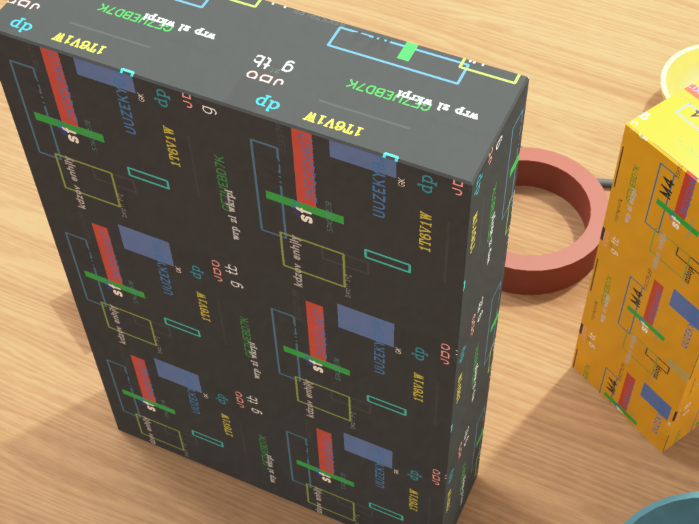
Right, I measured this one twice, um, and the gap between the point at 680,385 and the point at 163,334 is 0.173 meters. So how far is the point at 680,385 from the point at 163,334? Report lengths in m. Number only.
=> 0.173
